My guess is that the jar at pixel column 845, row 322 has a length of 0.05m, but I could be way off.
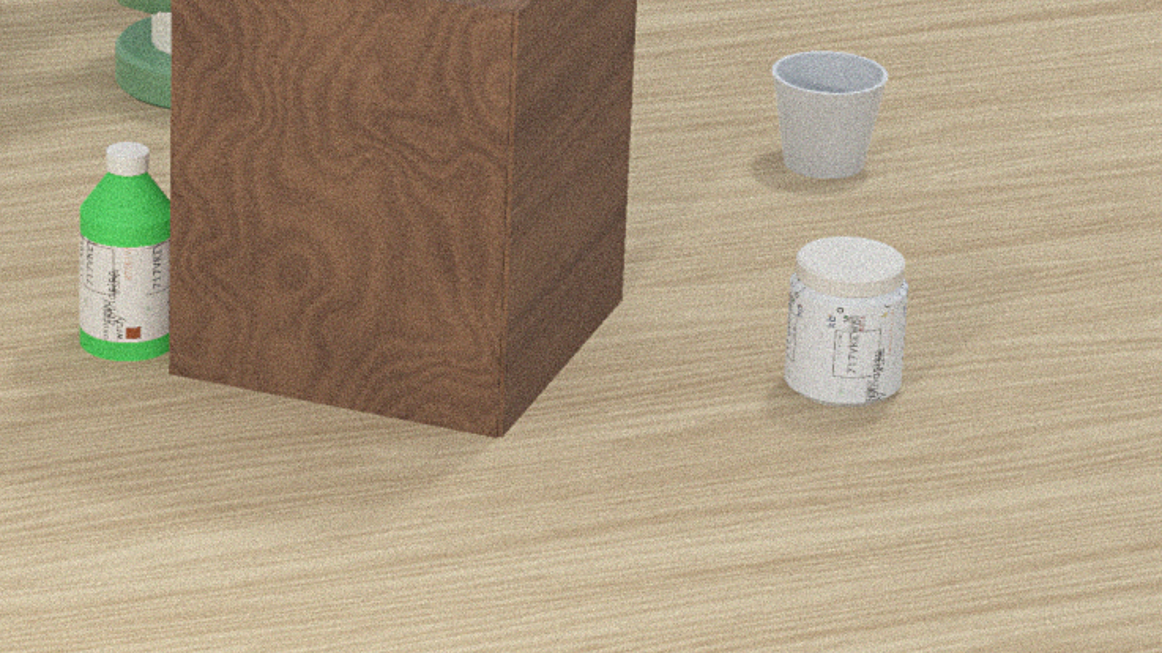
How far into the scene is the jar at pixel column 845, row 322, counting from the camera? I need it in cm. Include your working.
Real size ≈ 12.0 cm
Edges: (841, 406), (852, 236)
Size in pixels = √((852 - 841)² + (406 - 236)²) = 170 px
Focal length ≈ 4930 px
Distance from the camera = focal length × real size / size in pixels = 4930 × 12.0 / 170 = 348.0 cm
